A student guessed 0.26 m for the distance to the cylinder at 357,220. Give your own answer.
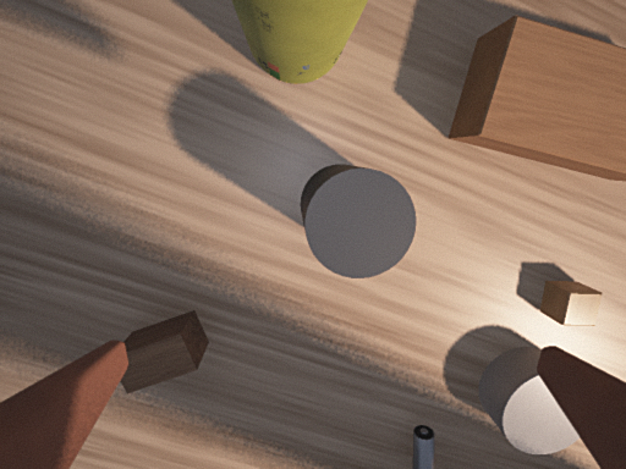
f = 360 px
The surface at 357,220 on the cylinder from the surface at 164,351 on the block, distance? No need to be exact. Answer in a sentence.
The Euclidean distance from the surface at 357,220 on the cylinder to the surface at 164,351 on the block measures 0.13 m.
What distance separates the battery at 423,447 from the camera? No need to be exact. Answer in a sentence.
The battery at 423,447 sits 0.25 m from the camera.
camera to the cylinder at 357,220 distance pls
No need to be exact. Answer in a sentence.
Seen from the camera, the cylinder at 357,220 lies at a depth of 0.15 m.
